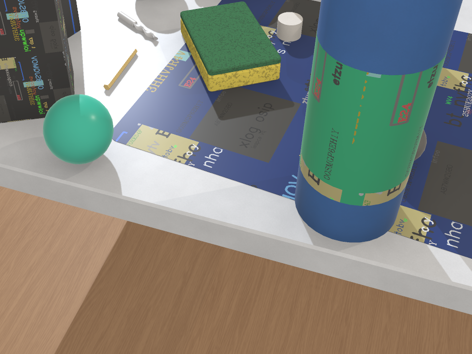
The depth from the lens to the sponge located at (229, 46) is 60 centimetres.
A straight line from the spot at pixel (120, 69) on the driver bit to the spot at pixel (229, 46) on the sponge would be 11 centimetres long.
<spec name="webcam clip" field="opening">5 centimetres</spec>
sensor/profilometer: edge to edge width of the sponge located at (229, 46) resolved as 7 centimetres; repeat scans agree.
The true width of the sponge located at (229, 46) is 7 centimetres.
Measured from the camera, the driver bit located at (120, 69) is 57 centimetres away.
